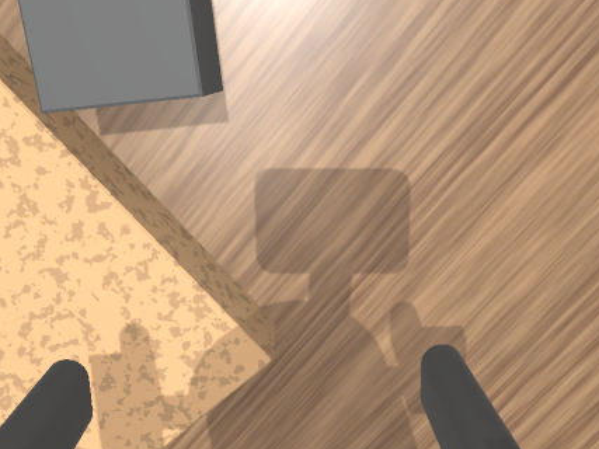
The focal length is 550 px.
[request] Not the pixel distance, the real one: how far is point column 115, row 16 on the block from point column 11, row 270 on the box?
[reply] 3.6 inches
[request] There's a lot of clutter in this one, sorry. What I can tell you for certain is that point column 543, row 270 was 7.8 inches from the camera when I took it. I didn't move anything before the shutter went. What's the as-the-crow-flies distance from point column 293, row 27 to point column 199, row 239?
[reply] 3.1 inches
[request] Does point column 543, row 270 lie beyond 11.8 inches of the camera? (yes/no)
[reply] no
